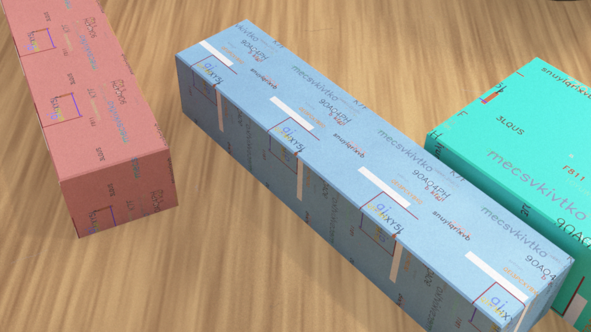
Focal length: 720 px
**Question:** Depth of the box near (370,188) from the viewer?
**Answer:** Approx. 293 millimetres.

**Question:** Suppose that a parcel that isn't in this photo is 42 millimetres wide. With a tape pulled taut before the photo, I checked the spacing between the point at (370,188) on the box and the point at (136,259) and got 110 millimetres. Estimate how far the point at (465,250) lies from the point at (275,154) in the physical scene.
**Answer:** Approx. 97 millimetres.

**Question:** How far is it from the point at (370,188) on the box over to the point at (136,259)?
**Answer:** 110 millimetres.

